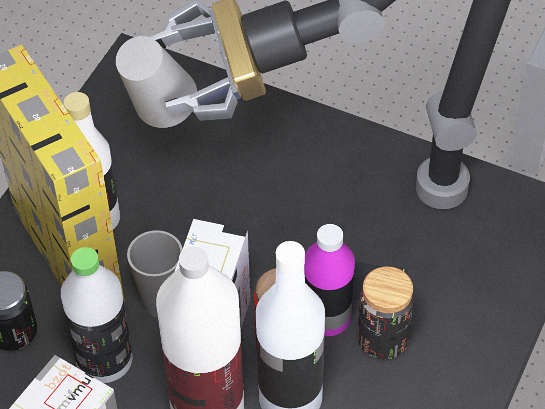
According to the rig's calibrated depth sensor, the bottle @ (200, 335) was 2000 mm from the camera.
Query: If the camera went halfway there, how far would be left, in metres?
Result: 1 m.
